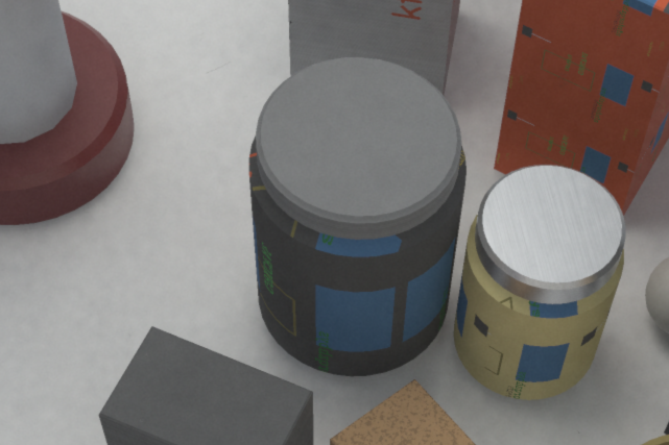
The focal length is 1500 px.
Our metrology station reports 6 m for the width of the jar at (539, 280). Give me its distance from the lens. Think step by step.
6 m can't be right, so I'll go by the picture.
True size ≈ 6.3 cm
Endpoints: (464, 263), (612, 300)
Apparent size = √((612 - 464)² + (300 - 263)²) = 153 px
Distance from the camera = focal length · true size / apparent size = 1500 · 6.3 / 153 = 61.8 cm
